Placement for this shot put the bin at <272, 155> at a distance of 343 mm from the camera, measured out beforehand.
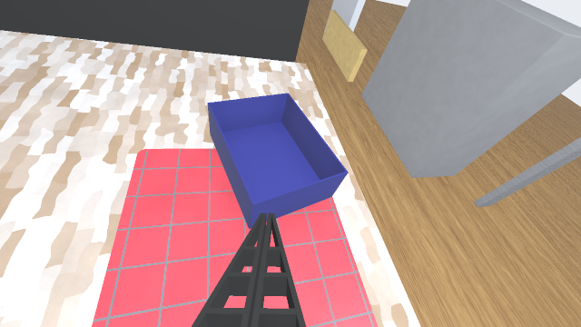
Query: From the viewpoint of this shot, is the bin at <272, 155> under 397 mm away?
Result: yes
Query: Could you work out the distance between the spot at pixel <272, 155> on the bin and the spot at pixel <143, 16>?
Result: 474 mm
